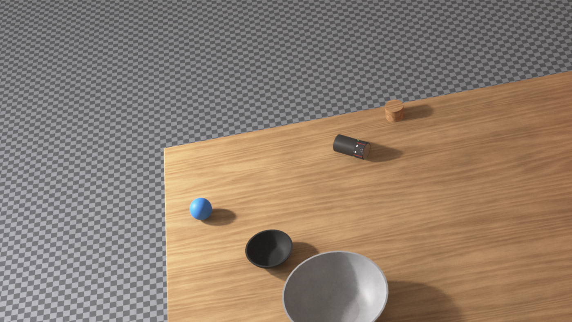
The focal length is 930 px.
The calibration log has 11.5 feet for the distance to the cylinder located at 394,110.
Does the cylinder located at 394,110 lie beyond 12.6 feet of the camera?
Nope.
